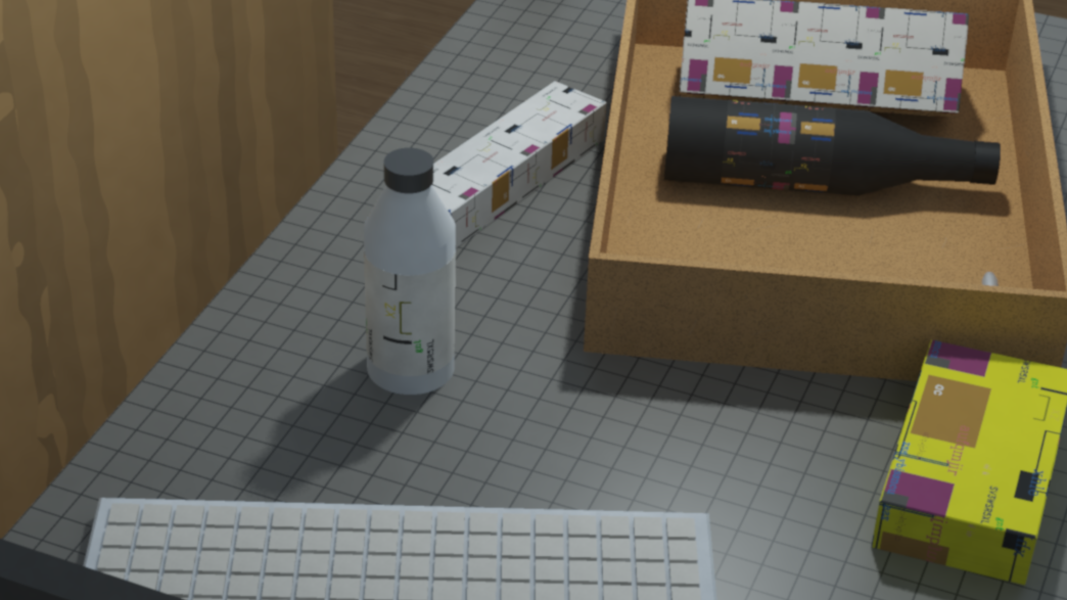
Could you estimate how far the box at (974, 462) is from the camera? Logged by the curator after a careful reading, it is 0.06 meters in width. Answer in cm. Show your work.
Physical size = 6.0 cm (your figure)
Opposite edges: (898, 441), (1050, 478)
Size in the image = √((1050 - 898)² + (478 - 441)²) = 156 px
Focal length ≈ 2100 px
Depth = focal length · physical size / size in the image = 2100 · 6.0 / 156 = 80.8 cm
